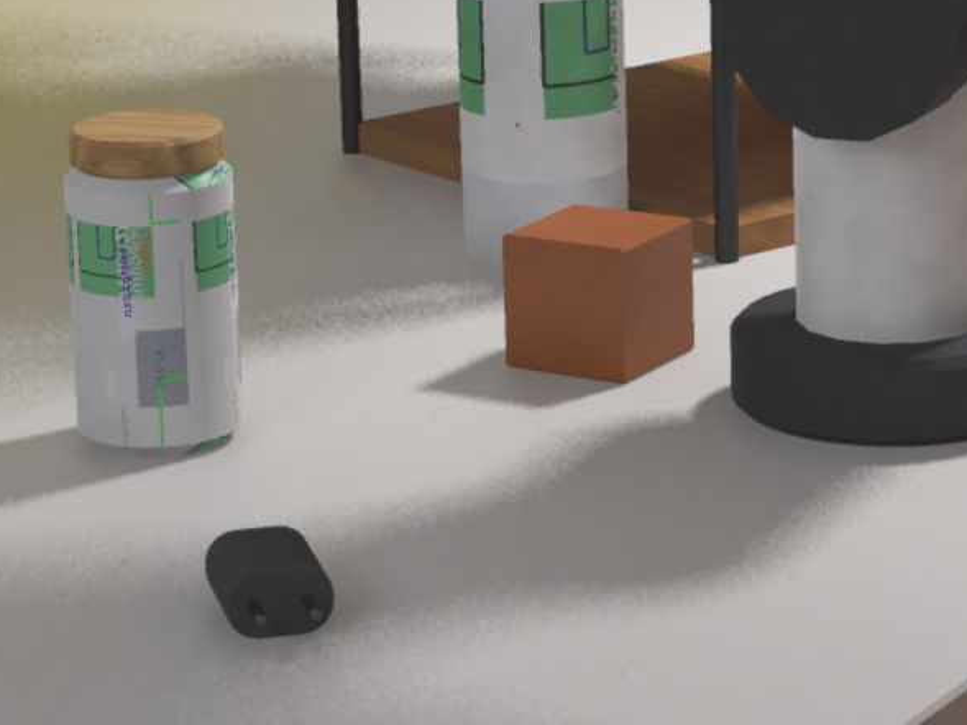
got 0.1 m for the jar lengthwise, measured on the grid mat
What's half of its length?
0.05 m
